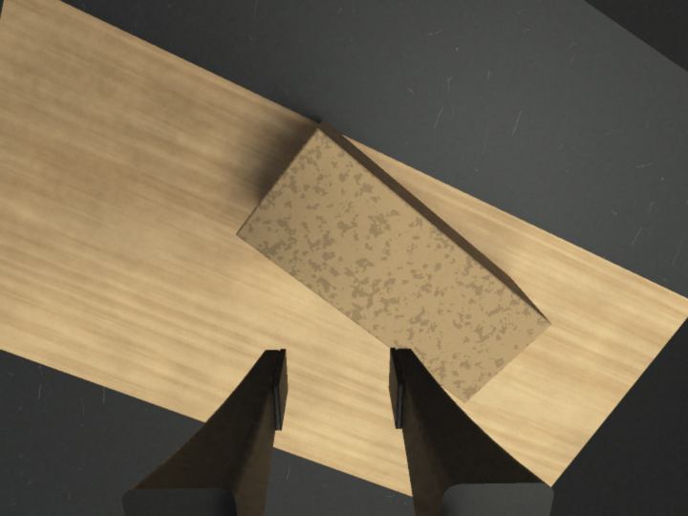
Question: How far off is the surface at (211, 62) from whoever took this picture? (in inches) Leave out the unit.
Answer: 10.7

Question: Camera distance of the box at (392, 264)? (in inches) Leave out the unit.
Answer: 9.4

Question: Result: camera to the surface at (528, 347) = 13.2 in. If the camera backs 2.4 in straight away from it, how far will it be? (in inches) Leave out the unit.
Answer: 15.6

